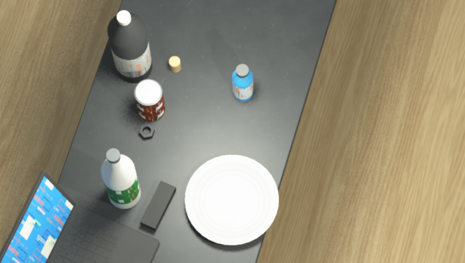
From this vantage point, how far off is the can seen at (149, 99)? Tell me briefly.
11.7ft or so.
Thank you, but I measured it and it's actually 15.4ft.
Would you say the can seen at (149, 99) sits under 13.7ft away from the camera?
no
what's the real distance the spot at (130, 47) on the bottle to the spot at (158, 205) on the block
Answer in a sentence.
It comes to 1.6ft.
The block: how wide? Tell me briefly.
0.2ft
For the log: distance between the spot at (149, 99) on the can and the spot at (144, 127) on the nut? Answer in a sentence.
It comes to 0.5ft.
